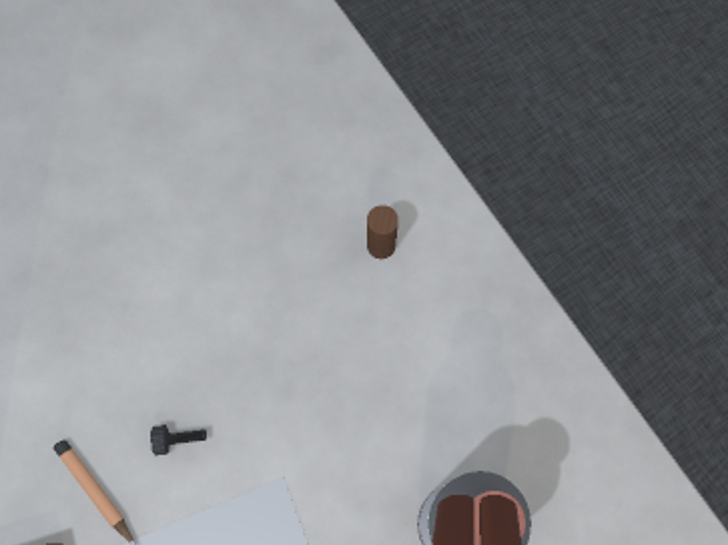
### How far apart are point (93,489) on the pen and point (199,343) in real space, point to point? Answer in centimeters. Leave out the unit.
11.4

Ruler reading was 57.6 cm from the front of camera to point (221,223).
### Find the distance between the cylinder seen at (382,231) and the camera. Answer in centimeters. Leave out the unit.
52

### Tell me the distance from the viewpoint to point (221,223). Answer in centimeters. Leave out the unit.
57.6

